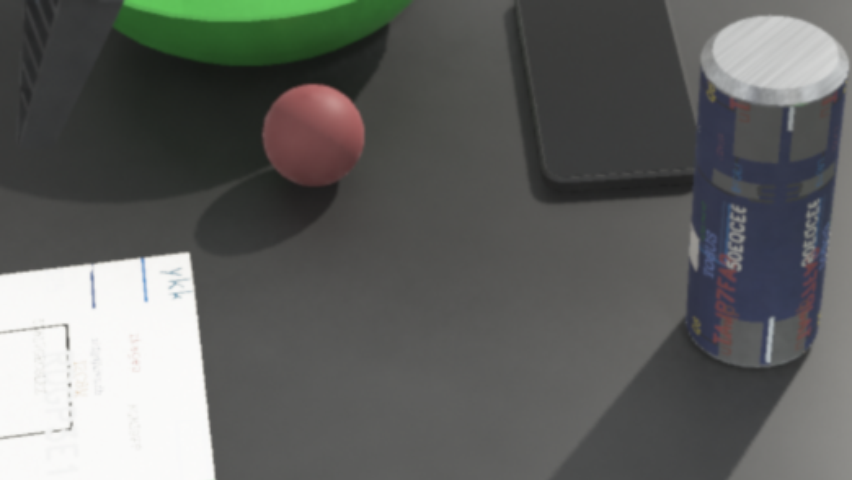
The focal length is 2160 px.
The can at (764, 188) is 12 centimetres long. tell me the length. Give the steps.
Real size = 12.0 cm (from the question)
So the length is 12.0 cm.
